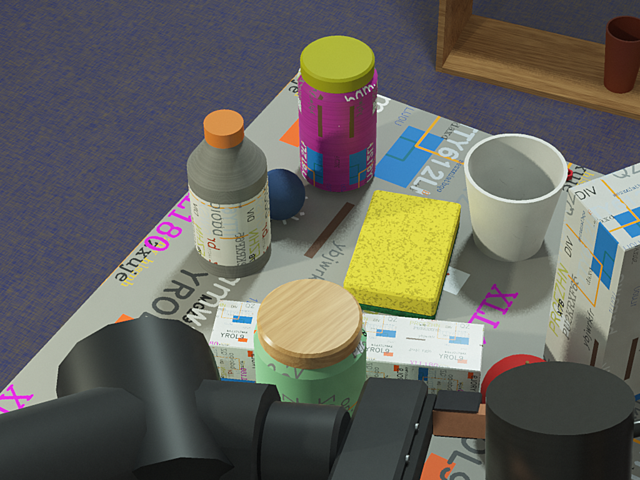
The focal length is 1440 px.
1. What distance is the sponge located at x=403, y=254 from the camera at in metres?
1.135 metres
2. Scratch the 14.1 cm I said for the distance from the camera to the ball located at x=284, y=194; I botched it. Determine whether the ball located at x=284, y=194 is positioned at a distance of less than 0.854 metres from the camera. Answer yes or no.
no
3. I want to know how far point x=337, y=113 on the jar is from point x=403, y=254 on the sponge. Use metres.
0.126 metres
